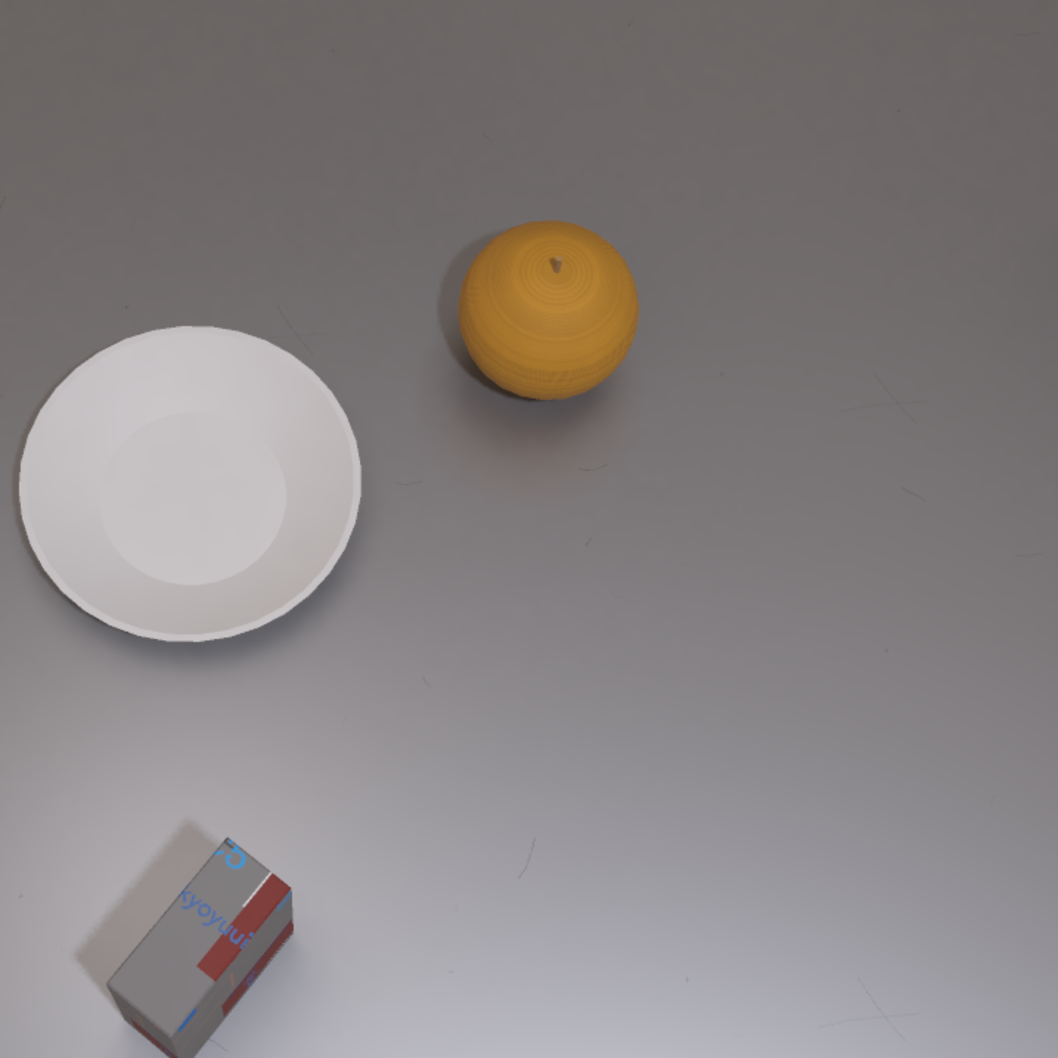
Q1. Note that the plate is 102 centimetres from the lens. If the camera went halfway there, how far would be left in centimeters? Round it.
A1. 51

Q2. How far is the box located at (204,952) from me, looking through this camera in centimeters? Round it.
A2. 84

